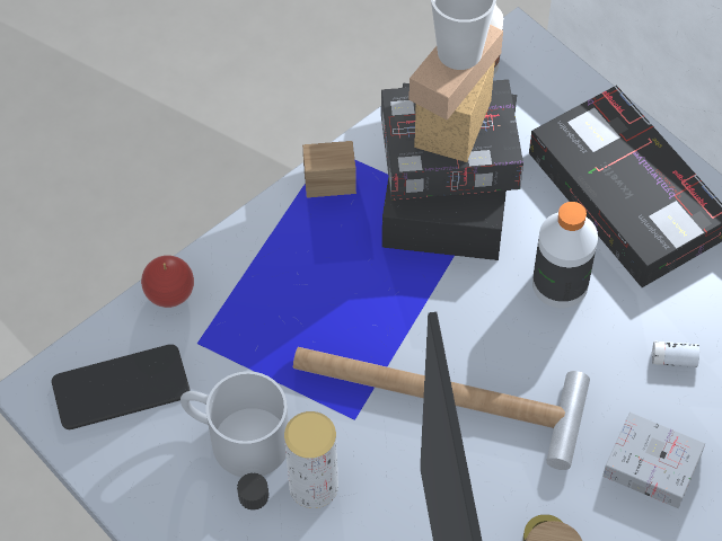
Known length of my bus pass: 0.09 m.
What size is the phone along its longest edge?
Roughly 0.15 m at its longest.
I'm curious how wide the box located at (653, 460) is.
That'd be about 0.09 m.
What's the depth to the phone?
Looks like 1.99 m.
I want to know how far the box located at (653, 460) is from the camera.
Roughly 1.91 m.
